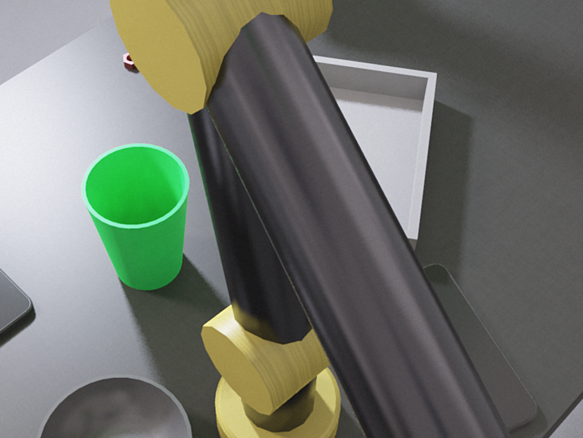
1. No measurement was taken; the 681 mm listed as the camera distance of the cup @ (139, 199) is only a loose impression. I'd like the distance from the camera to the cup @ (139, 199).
approx. 837 mm
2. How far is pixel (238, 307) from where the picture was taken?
approx. 612 mm
